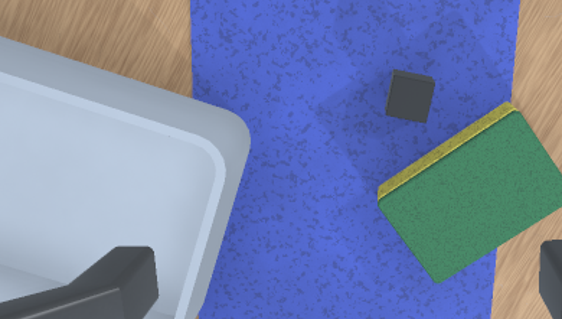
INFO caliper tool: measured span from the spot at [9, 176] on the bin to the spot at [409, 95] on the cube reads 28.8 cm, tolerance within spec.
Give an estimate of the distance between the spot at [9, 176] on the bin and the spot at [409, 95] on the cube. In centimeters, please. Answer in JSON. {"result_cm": 28.8}
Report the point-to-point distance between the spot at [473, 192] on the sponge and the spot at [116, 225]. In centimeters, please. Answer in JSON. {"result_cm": 25.4}
